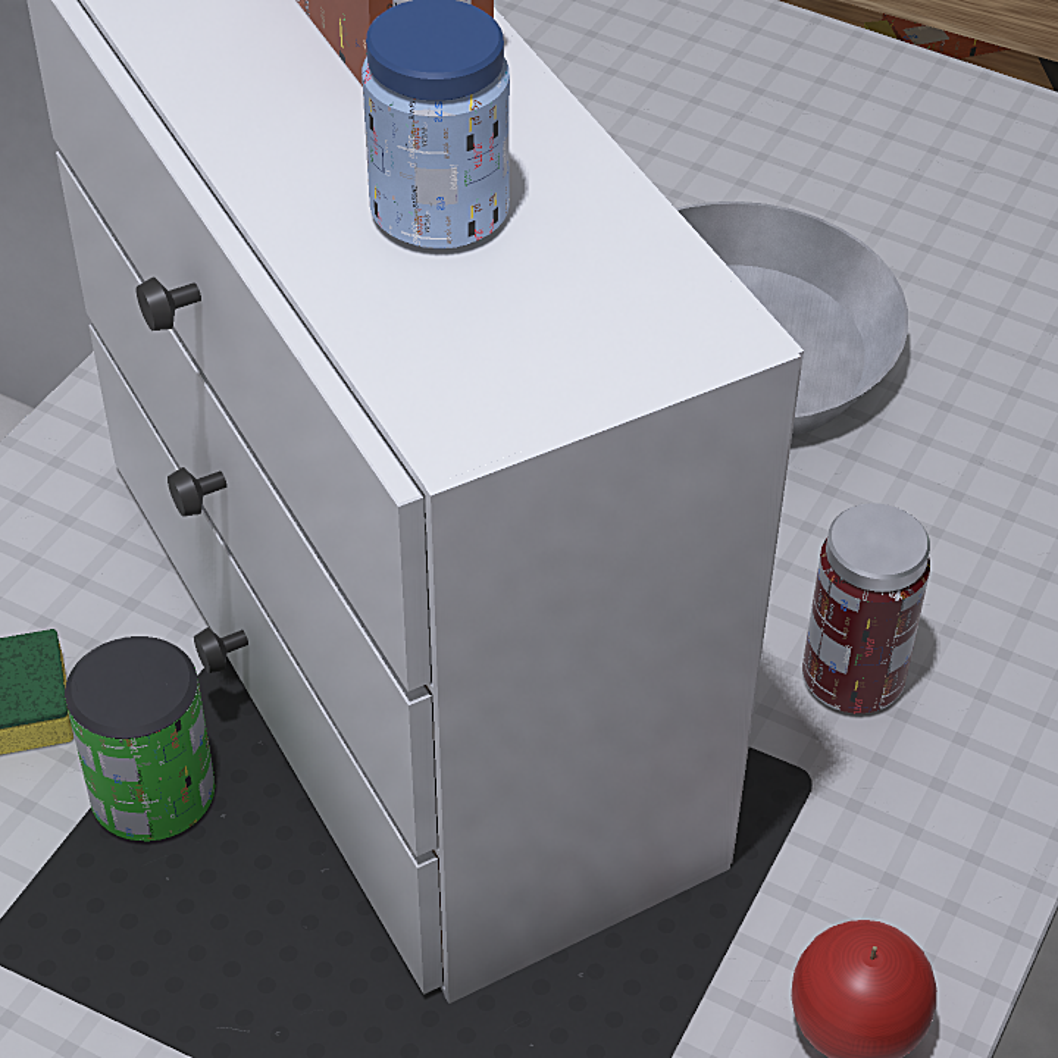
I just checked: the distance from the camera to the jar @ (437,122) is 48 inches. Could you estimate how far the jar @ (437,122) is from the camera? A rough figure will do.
48 inches
